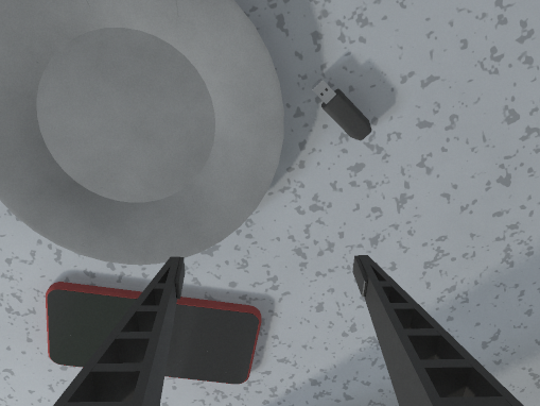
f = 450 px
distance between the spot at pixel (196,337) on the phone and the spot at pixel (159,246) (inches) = 3.4
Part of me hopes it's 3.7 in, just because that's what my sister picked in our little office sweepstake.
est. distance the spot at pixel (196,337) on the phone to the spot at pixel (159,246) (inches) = 3.4
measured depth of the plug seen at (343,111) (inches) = 10.3
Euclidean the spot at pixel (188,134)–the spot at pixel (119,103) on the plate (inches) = 1.7
